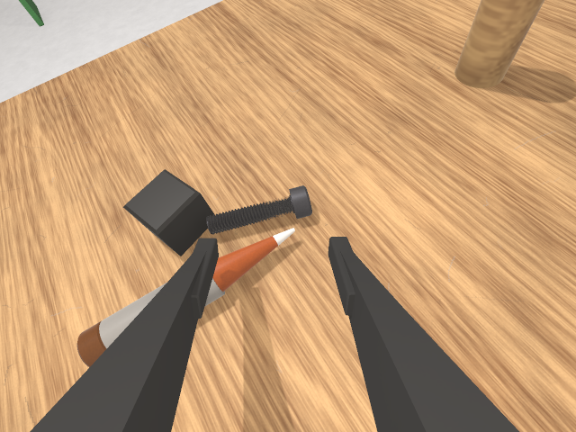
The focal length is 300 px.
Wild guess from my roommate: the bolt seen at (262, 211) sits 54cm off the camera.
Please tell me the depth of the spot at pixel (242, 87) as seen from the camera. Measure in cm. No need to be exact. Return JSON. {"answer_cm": 22}
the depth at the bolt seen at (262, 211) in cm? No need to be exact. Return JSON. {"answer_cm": 15}
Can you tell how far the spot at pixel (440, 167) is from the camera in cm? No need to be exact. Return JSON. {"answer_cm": 16}
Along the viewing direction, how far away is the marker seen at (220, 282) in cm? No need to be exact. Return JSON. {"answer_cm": 13}
